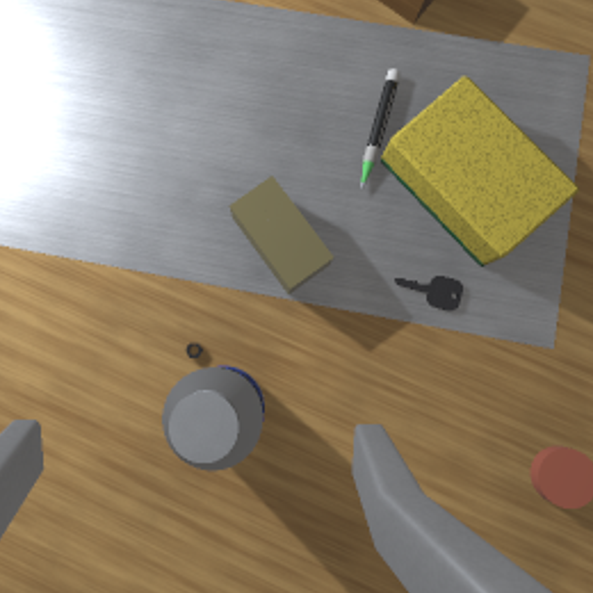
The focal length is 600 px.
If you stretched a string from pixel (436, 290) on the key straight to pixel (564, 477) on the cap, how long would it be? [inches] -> ~5.2 inches
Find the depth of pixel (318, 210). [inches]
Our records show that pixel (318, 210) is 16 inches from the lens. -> 16 inches
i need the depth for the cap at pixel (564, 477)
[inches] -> ~15.1 inches
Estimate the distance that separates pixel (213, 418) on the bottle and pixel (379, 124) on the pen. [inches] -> ~9.5 inches
